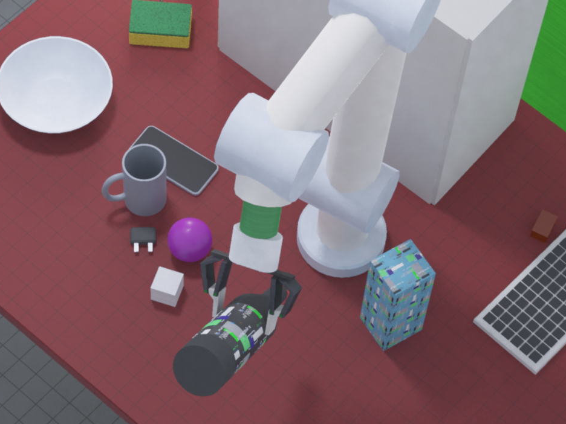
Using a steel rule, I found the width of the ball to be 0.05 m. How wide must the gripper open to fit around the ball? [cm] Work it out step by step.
True size = 5.0 cm (as stated)
Answer: 5.0 cm
